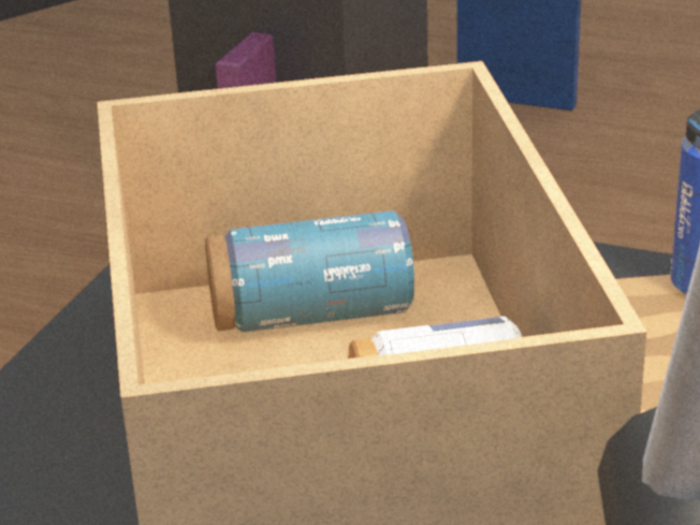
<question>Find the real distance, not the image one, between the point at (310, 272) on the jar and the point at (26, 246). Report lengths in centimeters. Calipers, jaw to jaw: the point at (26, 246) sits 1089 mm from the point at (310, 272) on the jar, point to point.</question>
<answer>108.9 cm.</answer>
